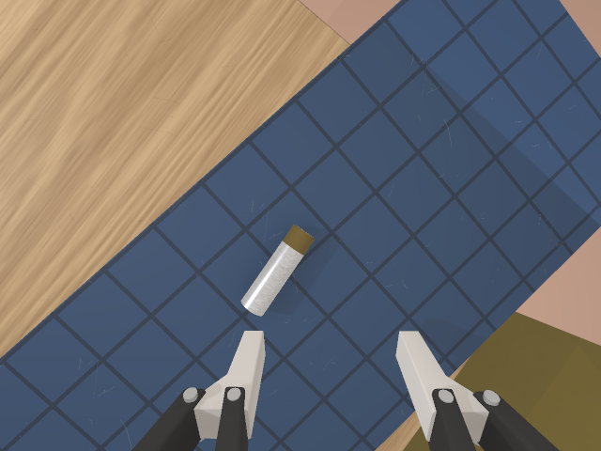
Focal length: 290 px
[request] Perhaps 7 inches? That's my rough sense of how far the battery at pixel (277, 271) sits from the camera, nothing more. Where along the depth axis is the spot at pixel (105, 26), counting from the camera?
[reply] Maybe 7.6 inches.
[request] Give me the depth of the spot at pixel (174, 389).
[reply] Maybe 8.1 inches.
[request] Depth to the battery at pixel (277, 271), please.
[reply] Around 7.5 inches.
